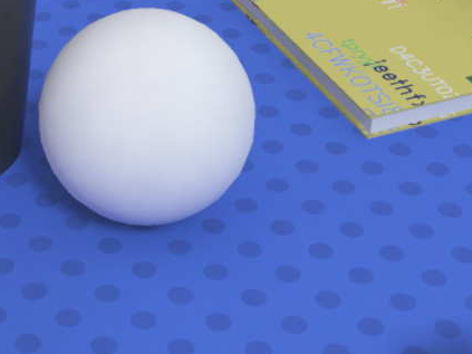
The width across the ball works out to 6.4 cm.
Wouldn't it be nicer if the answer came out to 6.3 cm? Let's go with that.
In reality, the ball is 6.4 cm wide.
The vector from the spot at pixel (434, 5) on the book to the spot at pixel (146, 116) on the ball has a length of 18.6 cm.
